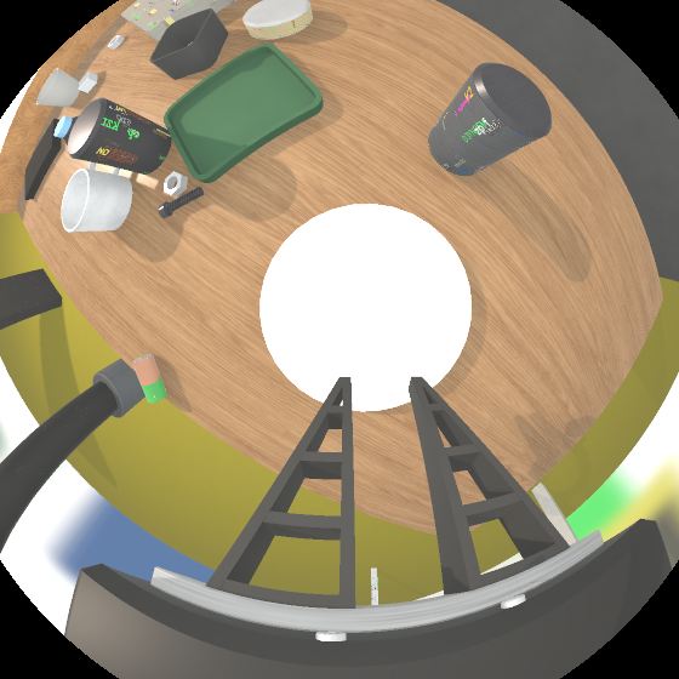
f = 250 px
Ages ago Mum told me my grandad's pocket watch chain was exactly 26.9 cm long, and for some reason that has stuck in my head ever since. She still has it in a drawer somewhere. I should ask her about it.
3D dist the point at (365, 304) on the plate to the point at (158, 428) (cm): 178.9
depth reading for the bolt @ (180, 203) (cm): 20.8
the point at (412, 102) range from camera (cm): 17.5
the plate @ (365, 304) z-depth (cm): 24.8
